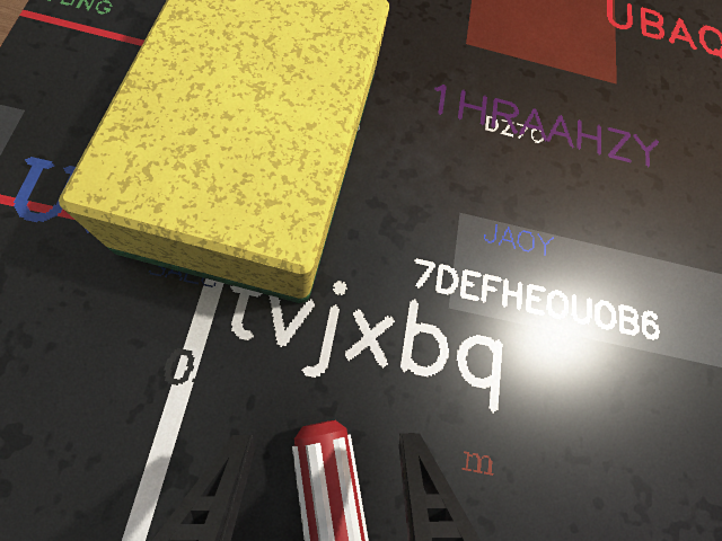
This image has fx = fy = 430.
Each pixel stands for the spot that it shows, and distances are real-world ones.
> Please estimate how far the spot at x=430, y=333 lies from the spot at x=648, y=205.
11.7cm
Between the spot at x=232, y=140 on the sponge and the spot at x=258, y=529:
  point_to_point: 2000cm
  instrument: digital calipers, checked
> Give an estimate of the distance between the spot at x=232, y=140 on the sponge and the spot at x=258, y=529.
I think there's been a mix-up: it looks like 11.7cm, not 2000cm.
